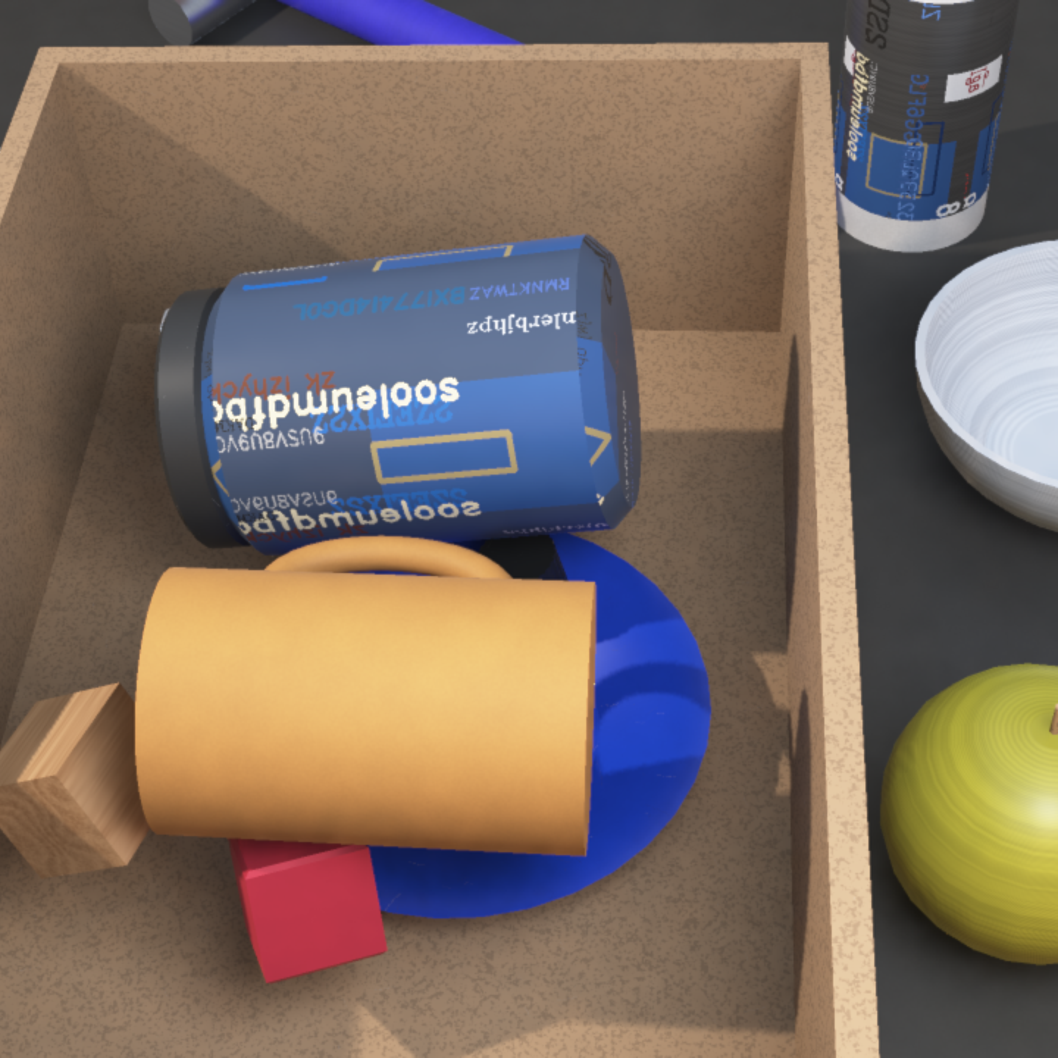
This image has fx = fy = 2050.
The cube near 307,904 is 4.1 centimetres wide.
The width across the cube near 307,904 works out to 4.1 centimetres.
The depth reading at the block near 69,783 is 61.4 centimetres.
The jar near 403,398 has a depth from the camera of 67.7 centimetres.
